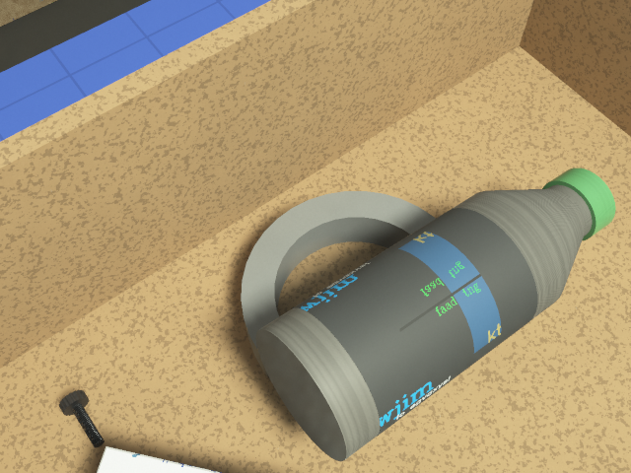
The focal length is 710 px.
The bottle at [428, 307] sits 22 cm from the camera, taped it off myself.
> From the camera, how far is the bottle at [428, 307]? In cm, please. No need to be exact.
22
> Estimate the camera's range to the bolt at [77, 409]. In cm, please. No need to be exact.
27
